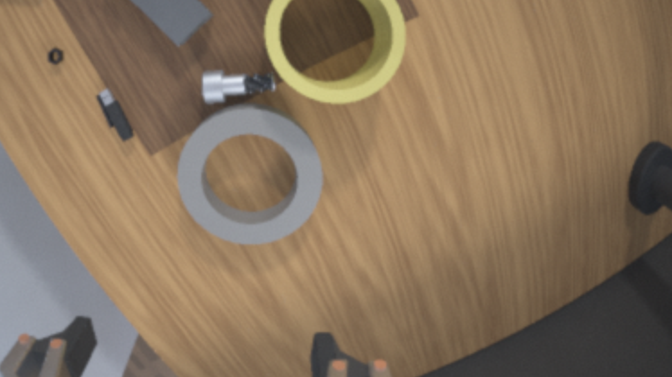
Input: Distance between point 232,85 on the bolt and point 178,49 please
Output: 5.6 cm
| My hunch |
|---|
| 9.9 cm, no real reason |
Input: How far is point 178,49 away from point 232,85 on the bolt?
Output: 5.6 cm
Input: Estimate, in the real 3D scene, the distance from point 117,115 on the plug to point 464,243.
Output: 34.1 cm
